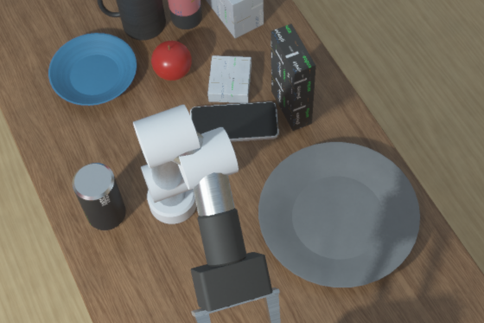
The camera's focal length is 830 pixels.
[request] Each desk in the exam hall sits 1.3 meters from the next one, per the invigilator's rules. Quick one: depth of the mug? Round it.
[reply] 1.5 meters
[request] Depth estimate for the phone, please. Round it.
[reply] 1.5 meters
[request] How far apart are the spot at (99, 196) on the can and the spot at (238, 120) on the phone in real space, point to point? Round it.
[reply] 0.3 meters
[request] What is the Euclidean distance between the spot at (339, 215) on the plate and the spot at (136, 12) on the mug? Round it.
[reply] 0.5 meters
